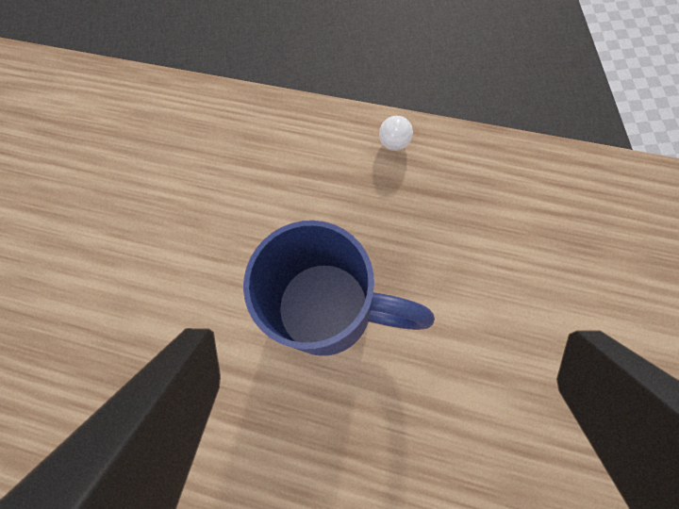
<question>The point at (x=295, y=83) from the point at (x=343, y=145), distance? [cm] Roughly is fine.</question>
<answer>8</answer>
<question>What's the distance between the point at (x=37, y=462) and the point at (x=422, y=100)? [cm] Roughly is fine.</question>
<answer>38</answer>
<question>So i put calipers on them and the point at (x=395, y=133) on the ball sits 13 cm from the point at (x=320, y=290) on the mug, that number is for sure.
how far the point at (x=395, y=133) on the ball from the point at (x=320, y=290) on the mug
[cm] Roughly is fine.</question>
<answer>13</answer>
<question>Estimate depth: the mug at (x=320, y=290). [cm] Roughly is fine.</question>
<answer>28</answer>
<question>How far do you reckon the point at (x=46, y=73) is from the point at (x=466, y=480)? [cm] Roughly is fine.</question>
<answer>48</answer>
